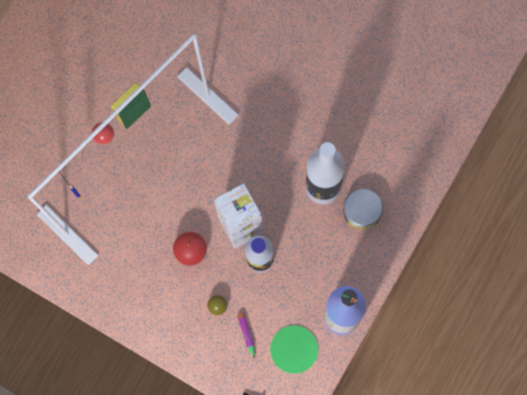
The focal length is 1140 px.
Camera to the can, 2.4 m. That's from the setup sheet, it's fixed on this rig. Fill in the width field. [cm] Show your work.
Distance ~ 240.0 cm, as given
Edge pixels: (345, 199), (380, 217)
Apparent size = sqrt((380 - 345)**2 + (217 - 199)**2) = 39 px
True size = distance * apparent size / focal length = 240.0 * 39 / 1140 = 8.2 cm
